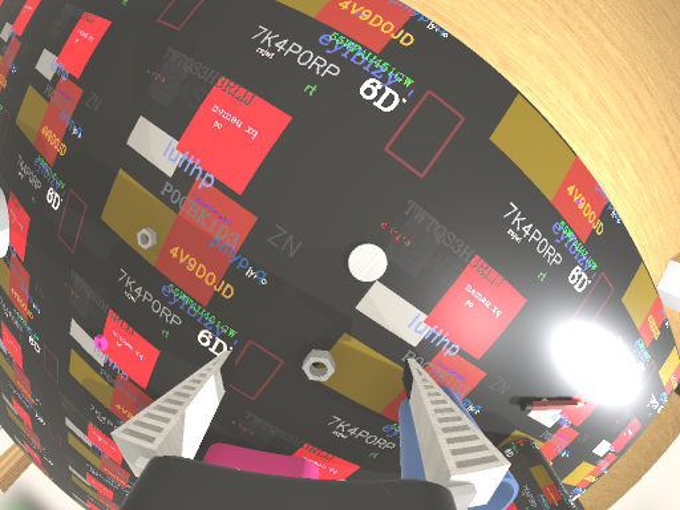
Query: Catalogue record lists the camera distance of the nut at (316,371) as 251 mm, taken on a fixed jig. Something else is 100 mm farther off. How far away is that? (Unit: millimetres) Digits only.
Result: 351
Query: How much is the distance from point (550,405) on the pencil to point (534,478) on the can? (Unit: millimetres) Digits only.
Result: 89
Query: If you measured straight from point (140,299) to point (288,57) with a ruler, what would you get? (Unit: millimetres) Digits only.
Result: 260
